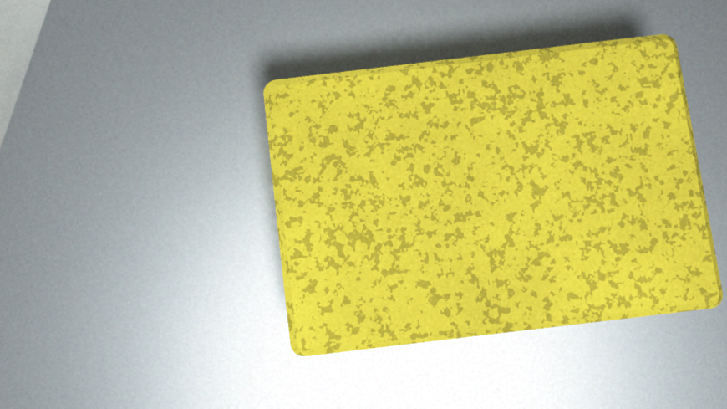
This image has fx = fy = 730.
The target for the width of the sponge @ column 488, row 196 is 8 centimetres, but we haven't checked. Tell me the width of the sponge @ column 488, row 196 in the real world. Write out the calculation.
Distance ≈ 18.5 cm
Endpoints: (475, 56), (507, 332)
Apparent span = √((507 - 475)² + (332 - 56)²) = 278 px
True span = distance × apparent span / focal length = 18.5 × 278 / 730 = 7.0 cm
